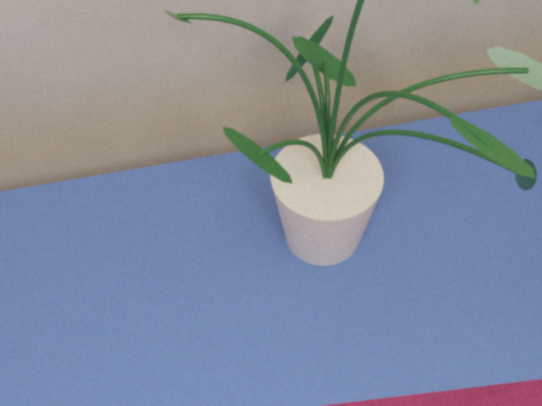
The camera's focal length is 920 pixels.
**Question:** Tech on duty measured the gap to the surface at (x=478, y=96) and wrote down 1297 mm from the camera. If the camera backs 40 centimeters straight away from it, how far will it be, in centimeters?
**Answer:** 169.7 centimeters

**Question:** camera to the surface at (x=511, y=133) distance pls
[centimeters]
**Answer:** ~115.4 centimeters

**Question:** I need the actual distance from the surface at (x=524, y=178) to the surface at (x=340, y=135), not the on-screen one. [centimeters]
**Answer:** ~19.6 centimeters

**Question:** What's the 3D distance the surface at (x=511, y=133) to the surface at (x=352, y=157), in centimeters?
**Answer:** ~27.4 centimeters

